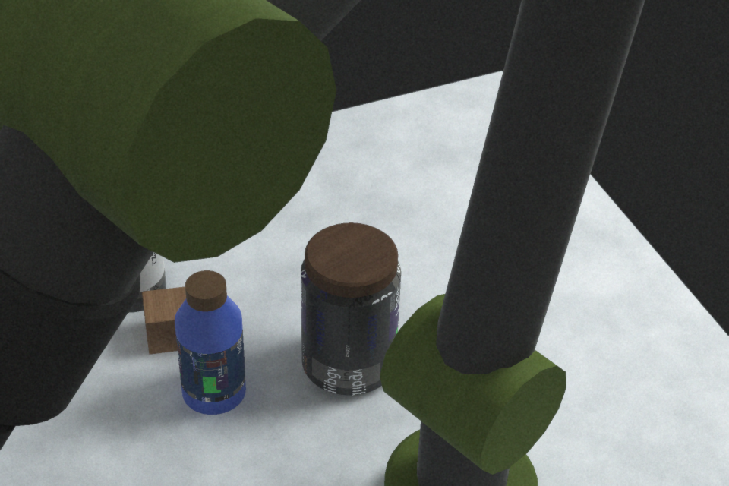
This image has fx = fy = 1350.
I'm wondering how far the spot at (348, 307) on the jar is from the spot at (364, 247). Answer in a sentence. My estimate is 48 mm.
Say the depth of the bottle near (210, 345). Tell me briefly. 993 mm from the camera.
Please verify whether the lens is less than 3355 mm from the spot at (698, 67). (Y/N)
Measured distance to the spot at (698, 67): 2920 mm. Y
